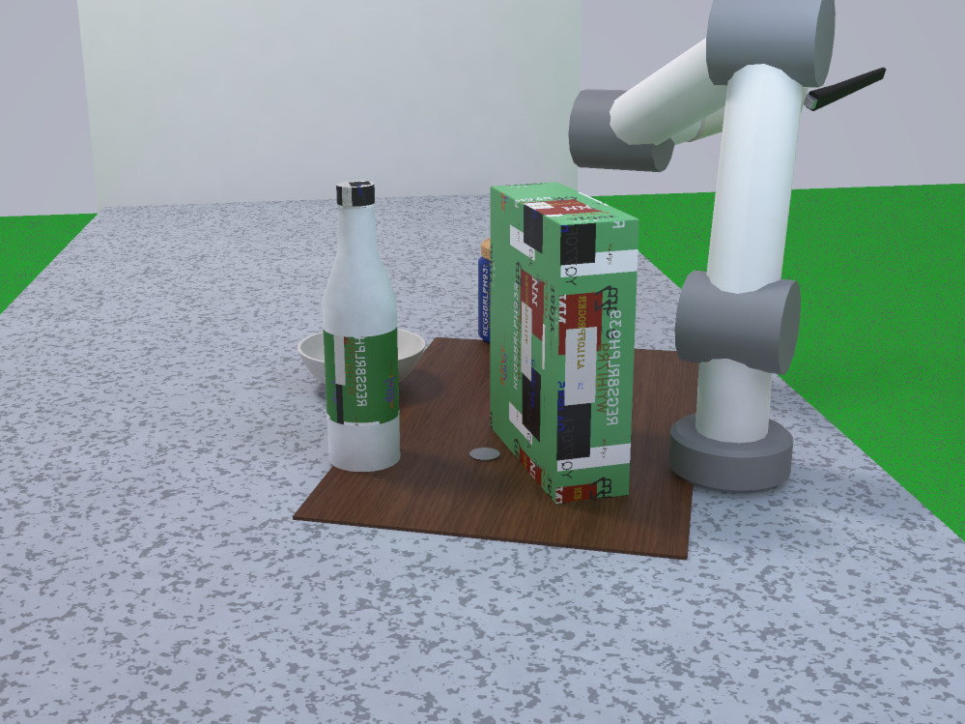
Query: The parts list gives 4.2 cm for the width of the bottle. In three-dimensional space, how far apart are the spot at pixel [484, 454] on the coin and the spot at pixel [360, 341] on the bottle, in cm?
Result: 10.9 cm
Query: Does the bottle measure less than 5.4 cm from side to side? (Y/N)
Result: Y
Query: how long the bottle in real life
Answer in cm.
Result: 17.1 cm
